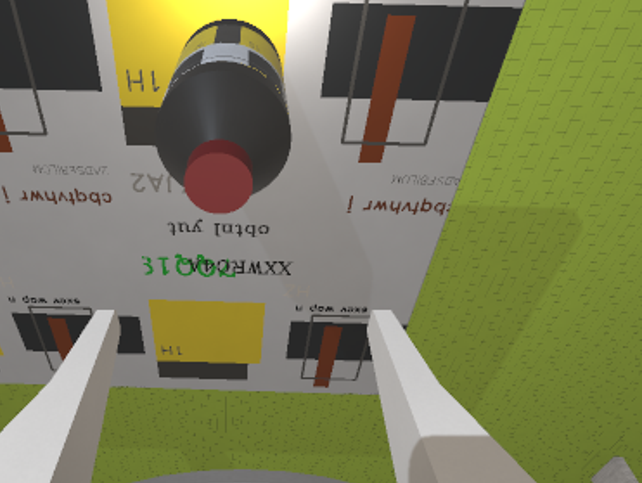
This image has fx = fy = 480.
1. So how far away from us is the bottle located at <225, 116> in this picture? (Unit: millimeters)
The distance from the camera to the bottle located at <225, 116> is 212 mm.
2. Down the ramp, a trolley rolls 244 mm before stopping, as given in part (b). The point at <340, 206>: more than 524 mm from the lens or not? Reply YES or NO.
NO
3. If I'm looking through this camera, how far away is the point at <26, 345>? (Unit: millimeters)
Along the camera's viewing axis, the point at <26, 345> is 441 mm out.
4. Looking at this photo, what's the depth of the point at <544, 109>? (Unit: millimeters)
The point at <544, 109> is at a depth of 1139 mm.
